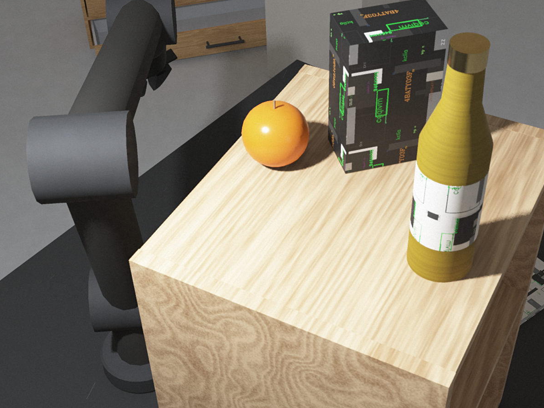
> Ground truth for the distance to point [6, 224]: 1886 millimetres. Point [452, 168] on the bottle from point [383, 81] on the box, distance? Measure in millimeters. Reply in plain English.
The straight-line distance between point [452, 168] on the bottle and point [383, 81] on the box is 128 millimeters.
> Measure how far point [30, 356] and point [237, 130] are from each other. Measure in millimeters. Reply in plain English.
The direct distance between point [30, 356] and point [237, 130] works out to 481 millimeters.
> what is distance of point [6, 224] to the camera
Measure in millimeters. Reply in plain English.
The distance from the camera to point [6, 224] is 1886 millimeters.
